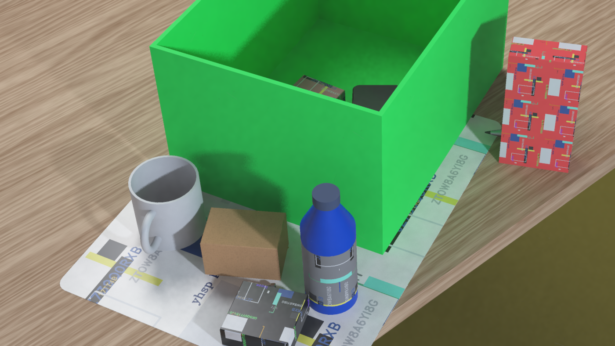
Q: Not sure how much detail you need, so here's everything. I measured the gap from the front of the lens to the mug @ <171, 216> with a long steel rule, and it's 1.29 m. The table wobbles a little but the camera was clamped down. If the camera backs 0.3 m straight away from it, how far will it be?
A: 1.59 m
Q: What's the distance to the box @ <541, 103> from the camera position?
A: 1.33 m
